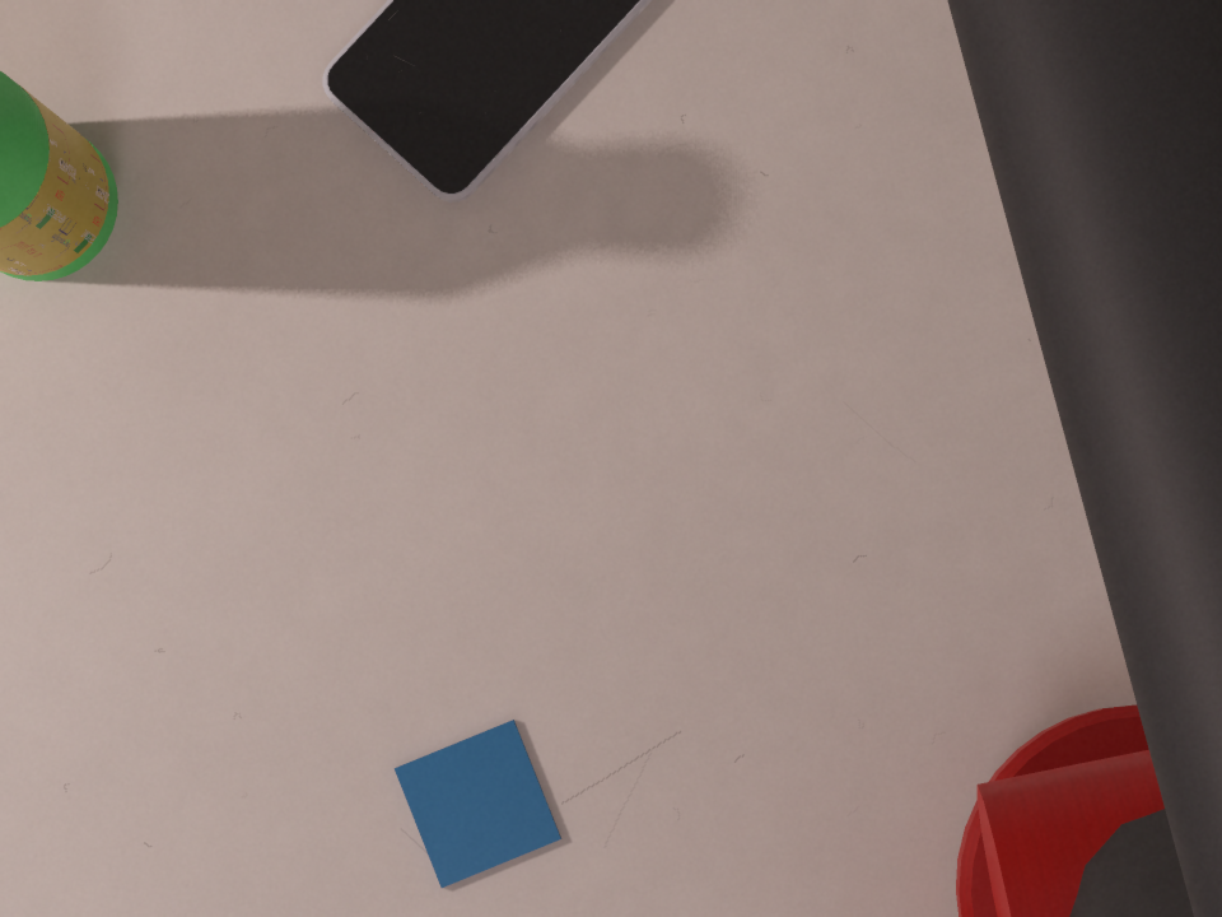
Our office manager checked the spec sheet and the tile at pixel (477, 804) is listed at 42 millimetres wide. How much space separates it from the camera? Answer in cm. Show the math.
Actual size = 4.2 cm (your figure)
Edges: (418, 827), (538, 779)
Apparent size = √((538 − 418)² + (827 − 779)²) = 129 px
Focal length ≈ 3140 px
Depth = focal length × actual size ÷ apparent size = 3140 × 4.2 ÷ 129 = 102.2 cm
